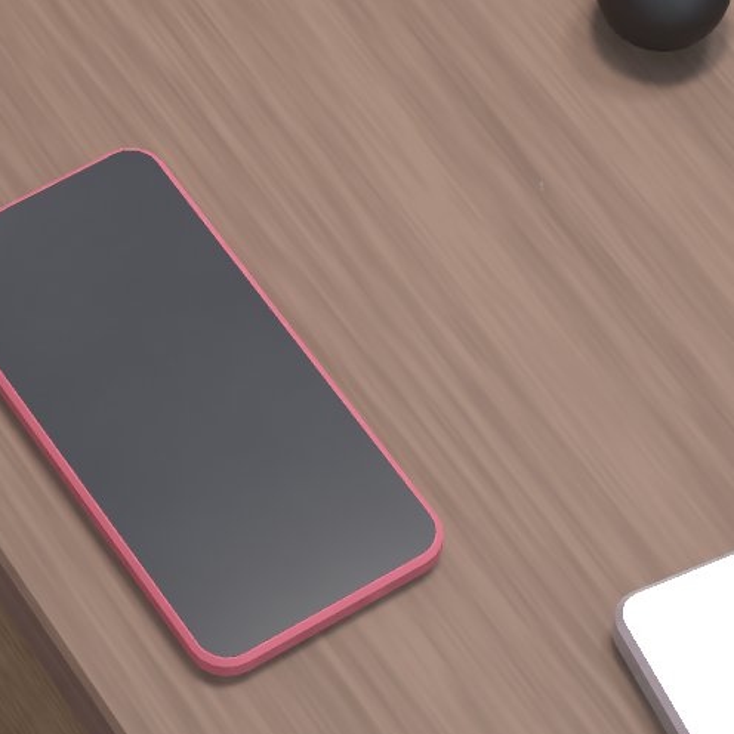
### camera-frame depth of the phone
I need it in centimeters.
105.6

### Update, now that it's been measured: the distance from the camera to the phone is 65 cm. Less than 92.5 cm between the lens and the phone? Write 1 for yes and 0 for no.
1

